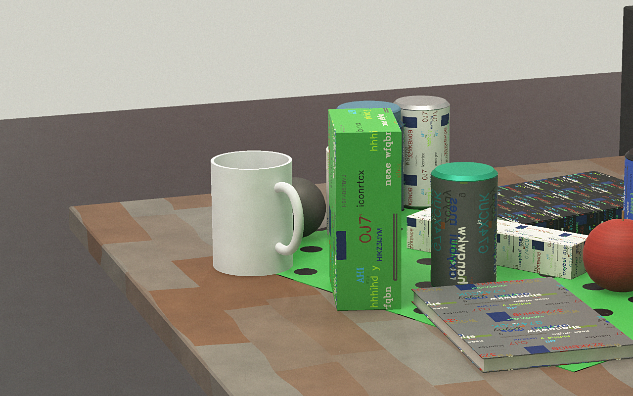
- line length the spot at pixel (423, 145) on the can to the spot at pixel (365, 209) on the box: 1.2 feet
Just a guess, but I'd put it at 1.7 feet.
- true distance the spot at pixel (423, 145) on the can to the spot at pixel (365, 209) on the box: 1.2 feet
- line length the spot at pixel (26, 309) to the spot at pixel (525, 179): 7.6 feet
